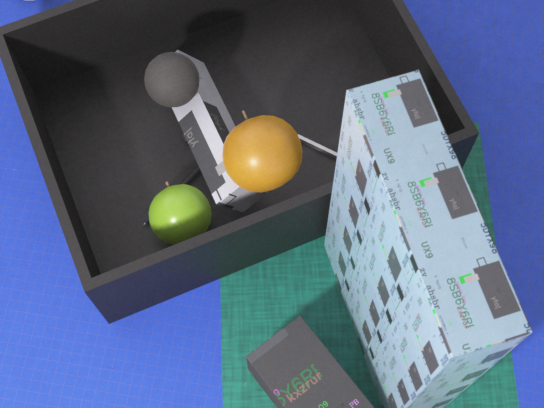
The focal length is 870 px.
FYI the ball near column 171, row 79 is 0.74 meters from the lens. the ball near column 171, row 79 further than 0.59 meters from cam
yes
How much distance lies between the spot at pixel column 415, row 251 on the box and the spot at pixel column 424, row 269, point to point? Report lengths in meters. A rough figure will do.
0.01 meters
